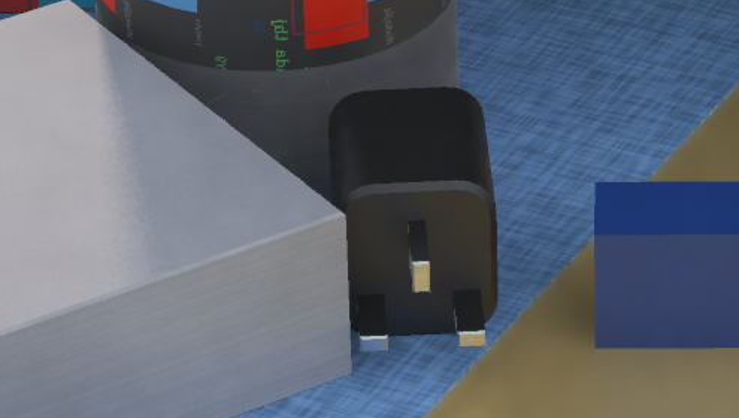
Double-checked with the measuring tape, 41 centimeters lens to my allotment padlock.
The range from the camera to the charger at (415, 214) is 108.5 centimeters.
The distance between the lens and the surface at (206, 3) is 112.5 centimeters.
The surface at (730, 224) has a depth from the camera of 108.5 centimeters.
